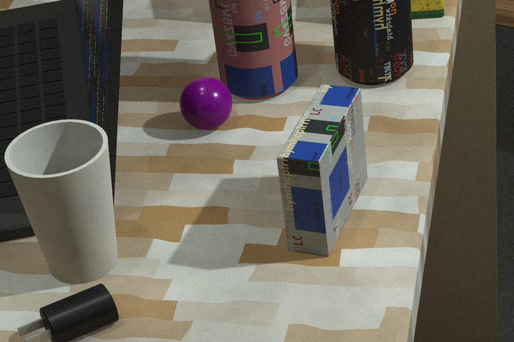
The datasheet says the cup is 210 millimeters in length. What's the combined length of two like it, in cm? 42 centimetres
